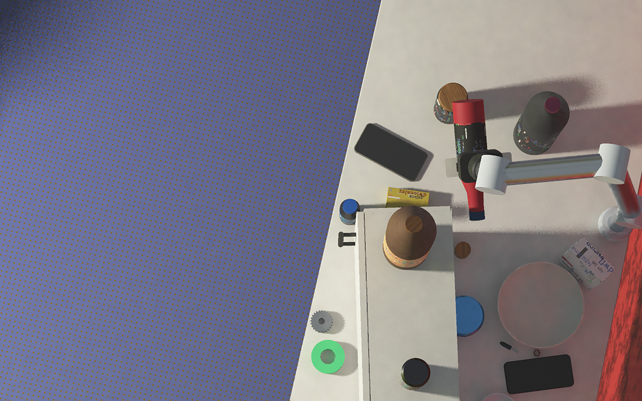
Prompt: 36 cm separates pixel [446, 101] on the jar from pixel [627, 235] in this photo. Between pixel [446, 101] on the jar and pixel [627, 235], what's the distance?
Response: 36 cm

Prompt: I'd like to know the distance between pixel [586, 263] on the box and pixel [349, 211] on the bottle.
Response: ~37 cm

